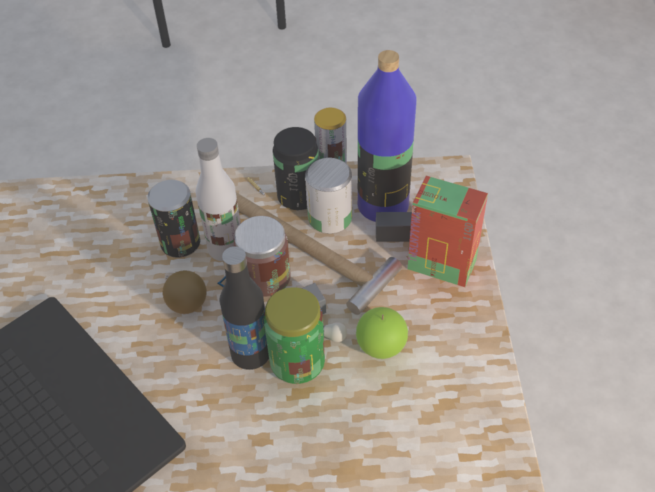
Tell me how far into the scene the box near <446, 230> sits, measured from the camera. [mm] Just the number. 1263
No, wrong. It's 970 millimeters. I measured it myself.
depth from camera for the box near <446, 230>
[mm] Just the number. 970
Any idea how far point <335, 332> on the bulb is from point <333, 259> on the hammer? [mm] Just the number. 106
